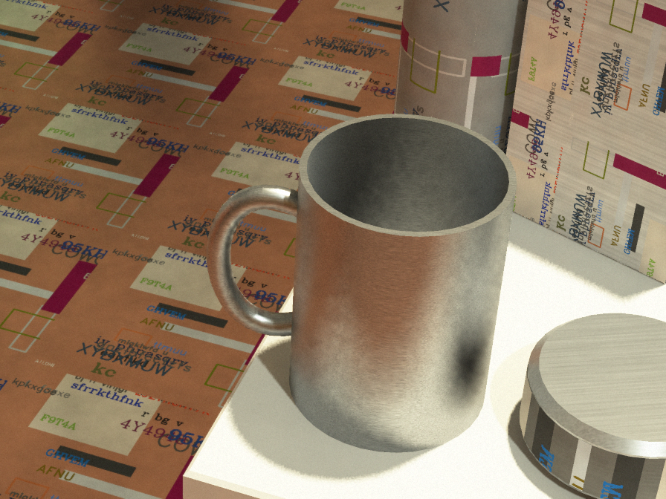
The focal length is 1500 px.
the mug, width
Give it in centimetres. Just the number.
11.9
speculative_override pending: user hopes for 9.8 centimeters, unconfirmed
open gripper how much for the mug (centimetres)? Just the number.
11.9
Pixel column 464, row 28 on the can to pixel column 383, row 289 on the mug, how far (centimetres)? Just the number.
18.5
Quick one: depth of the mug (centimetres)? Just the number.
56.5
